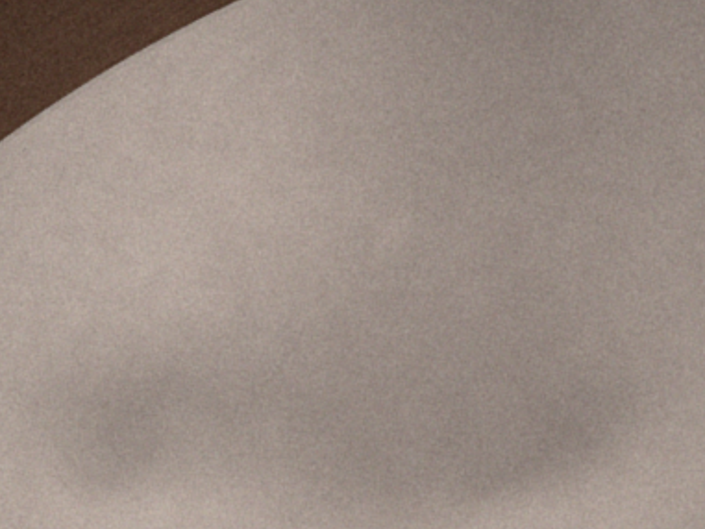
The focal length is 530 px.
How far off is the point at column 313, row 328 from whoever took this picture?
11.4 cm.
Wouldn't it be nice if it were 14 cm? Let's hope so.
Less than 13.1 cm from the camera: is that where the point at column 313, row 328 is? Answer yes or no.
Yes.
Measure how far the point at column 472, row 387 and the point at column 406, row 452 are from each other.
2.2 cm.
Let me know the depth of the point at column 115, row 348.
11 cm.
